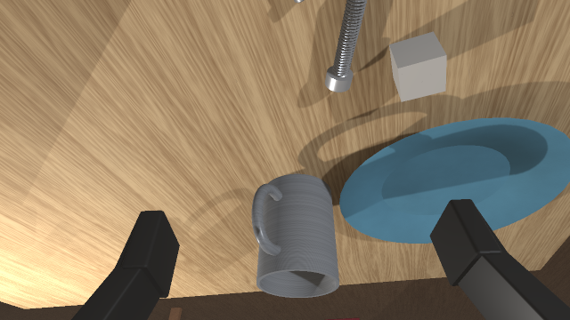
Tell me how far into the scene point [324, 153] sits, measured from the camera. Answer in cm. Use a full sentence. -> The distance between the lens and point [324, 153] is 30.2 centimeters.
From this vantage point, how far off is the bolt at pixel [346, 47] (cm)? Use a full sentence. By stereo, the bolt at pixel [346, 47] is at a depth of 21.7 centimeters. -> The z-distance from the camera to the bolt at pixel [346, 47] is 21.7 centimeters.
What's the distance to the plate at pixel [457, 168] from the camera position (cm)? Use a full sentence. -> The depth of the plate at pixel [457, 168] is 33.1 centimeters.
